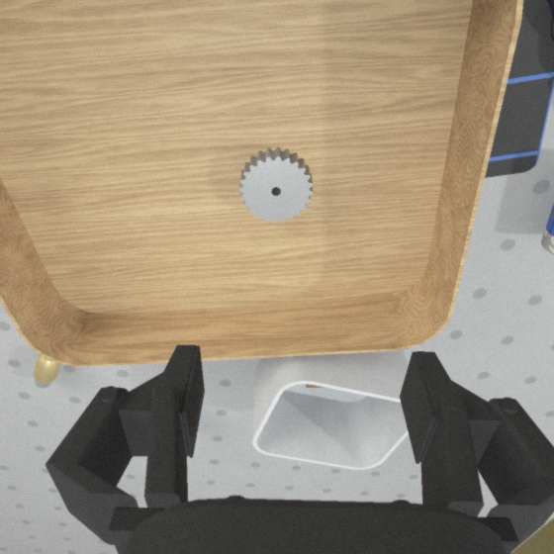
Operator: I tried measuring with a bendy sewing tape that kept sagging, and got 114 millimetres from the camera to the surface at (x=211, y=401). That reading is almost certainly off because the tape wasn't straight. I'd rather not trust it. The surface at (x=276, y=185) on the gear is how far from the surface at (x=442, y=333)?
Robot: 220 millimetres
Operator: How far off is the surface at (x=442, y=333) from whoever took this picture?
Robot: 413 millimetres
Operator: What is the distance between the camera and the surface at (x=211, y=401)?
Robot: 473 millimetres
